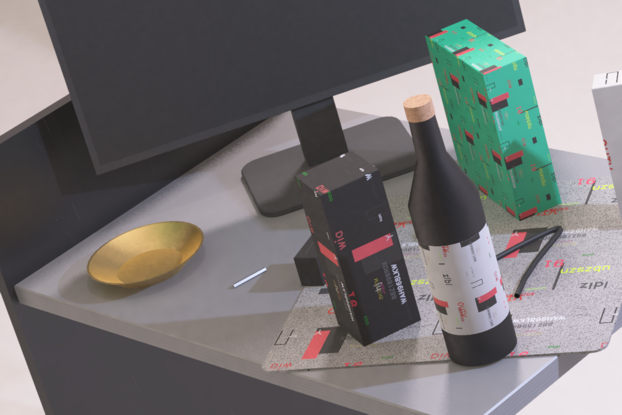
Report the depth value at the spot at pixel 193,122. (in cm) 297 cm
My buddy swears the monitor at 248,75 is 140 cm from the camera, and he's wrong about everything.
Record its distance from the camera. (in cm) 296 cm
